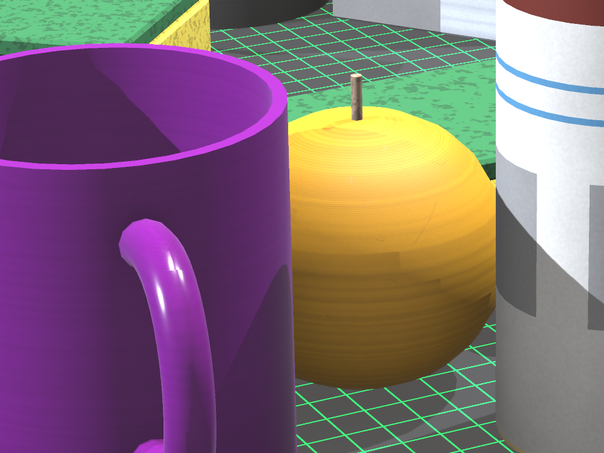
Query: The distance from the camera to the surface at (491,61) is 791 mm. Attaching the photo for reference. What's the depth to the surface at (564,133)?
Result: approximately 575 mm
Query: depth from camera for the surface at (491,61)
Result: 791 mm
